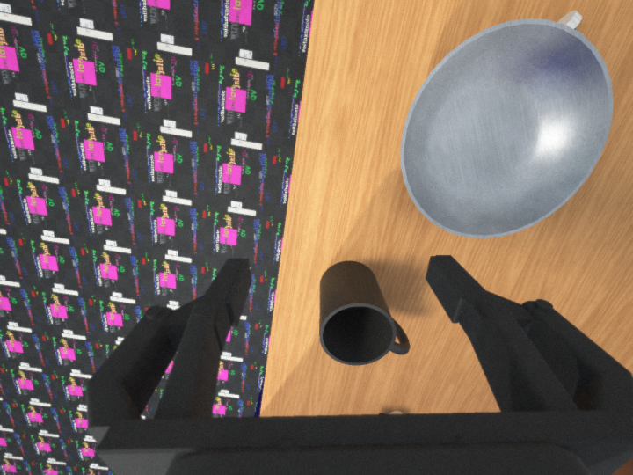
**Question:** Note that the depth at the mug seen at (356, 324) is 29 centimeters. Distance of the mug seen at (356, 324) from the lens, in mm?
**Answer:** 290 mm.

